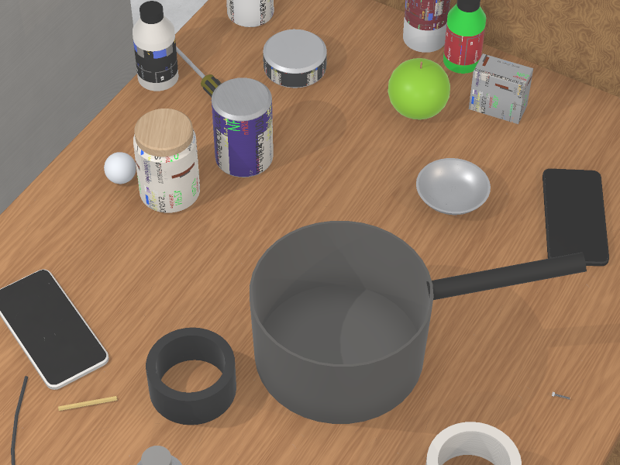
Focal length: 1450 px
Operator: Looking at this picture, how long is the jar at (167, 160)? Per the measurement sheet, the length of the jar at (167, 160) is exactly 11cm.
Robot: 11cm
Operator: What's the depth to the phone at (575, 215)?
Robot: 152cm
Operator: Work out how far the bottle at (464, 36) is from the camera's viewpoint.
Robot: 162cm
